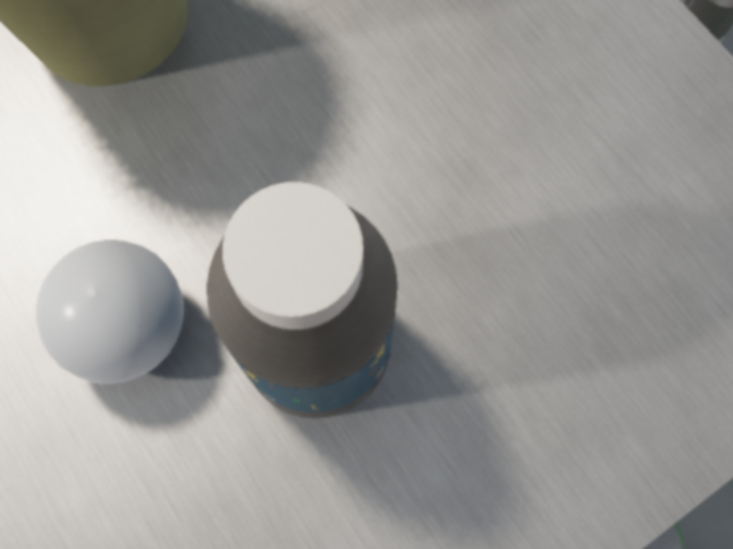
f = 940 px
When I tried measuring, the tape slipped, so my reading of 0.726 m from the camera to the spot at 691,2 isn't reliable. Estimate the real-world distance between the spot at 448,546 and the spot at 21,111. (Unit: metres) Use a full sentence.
Measured in 3D, the distance from the spot at 448,546 to the spot at 21,111 is 0.202 m.

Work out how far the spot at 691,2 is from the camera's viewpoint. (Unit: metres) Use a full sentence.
The distance from the camera to the spot at 691,2 is 0.916 m.

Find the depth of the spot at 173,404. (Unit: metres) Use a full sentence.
Seen from the camera, the spot at 173,404 lies at a depth of 0.297 m.

